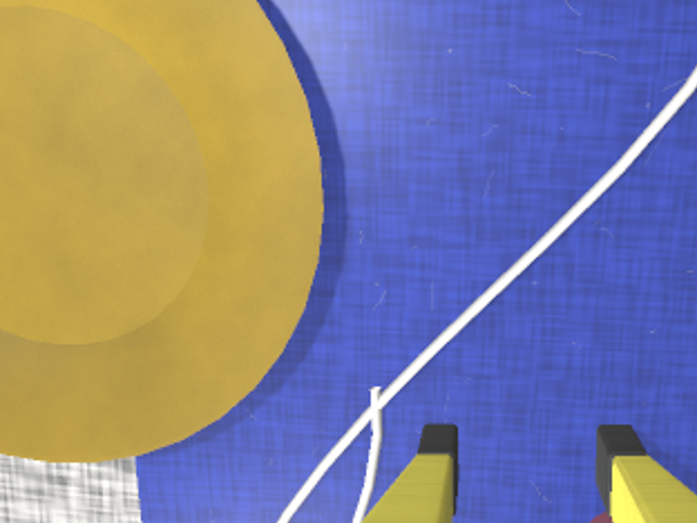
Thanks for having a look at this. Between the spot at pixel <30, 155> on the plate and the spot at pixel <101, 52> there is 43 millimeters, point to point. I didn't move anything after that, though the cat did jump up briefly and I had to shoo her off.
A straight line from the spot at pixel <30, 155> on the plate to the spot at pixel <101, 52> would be 43 millimeters long.
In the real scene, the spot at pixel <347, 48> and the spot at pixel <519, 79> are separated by 55 millimeters, point to point.
